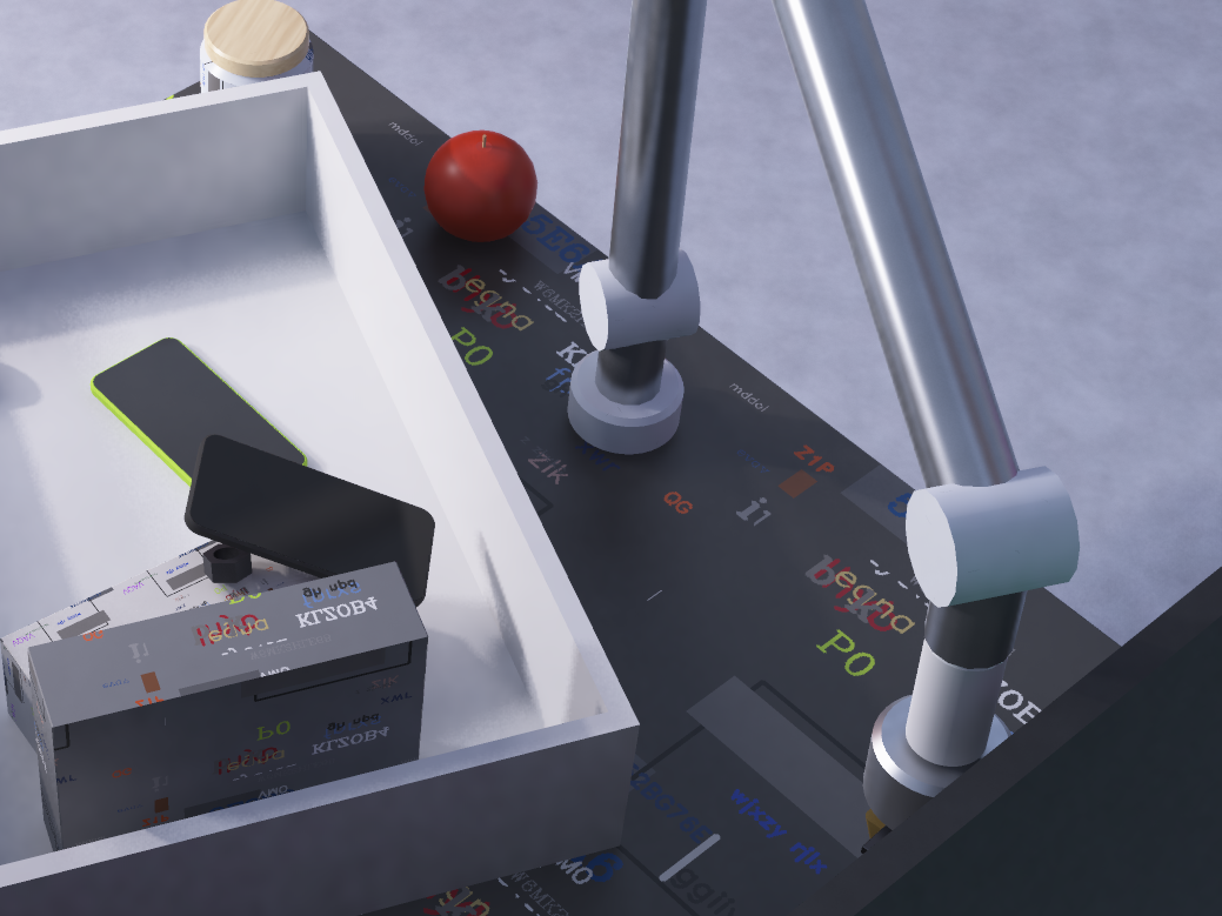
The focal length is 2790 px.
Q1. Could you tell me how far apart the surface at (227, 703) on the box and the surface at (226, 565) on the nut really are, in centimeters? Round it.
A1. Around 16cm.

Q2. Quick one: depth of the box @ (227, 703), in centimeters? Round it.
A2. Approximately 154cm.

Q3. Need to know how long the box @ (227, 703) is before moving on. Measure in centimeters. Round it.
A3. It's about 22cm long.

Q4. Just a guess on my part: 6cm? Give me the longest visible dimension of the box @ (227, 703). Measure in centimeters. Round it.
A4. Maybe 22cm.

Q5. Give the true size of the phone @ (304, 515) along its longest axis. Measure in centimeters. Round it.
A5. That's around 16cm.

